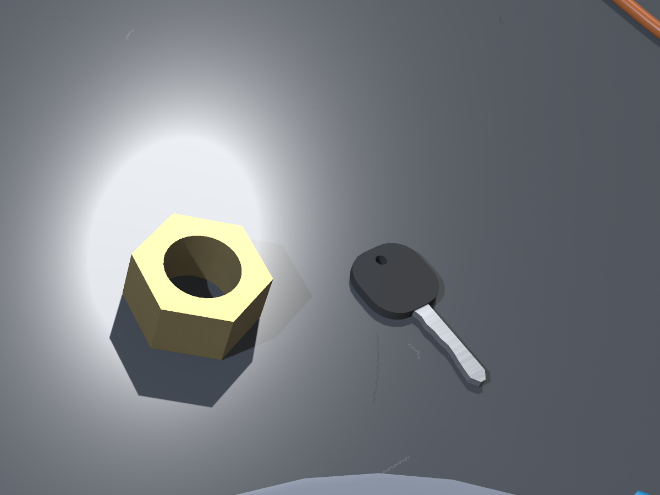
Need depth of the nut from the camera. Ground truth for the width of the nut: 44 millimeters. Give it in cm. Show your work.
Actual size = 4.4 cm (from the question)
Edges: (126, 274), (266, 299)
Size in the image = √((266 − 126)² + (299 − 274)²) = 142 px
Focal length ≈ 1660 px
Distance from the camera = focal length × actual size / size in the image = 1660 × 4.4 / 142 = 51.4 cm
